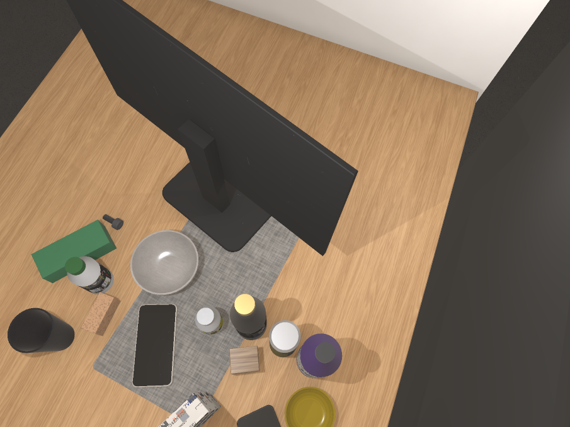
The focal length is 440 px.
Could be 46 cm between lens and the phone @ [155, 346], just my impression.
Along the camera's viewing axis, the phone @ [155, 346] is 84 cm out.
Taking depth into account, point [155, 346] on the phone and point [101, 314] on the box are 12 cm apart.
